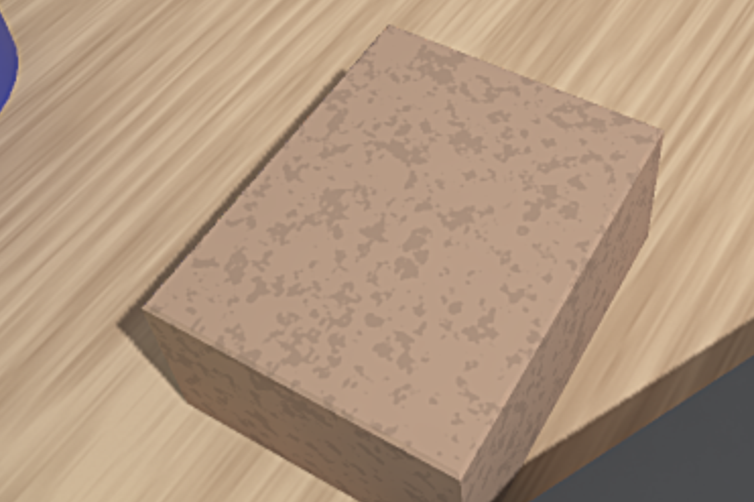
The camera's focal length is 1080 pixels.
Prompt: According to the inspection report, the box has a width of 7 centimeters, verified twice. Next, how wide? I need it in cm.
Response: Using the given value, 7 centimeters.

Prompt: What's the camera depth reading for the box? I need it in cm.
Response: 19 centimeters from the camera.

